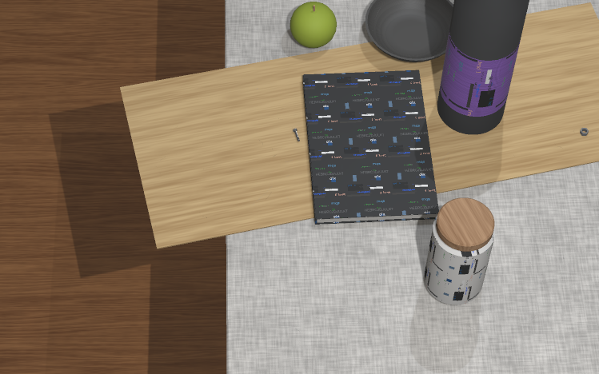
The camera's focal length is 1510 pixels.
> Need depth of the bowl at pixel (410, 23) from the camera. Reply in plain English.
The camera sees the bowl at pixel (410, 23) at a depth of 2.1 meters.
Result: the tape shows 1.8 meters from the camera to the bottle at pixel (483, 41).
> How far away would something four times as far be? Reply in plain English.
That would be 7.2 meters.
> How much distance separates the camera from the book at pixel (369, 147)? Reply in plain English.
The scene depth at the book at pixel (369, 147) is 1.9 meters.
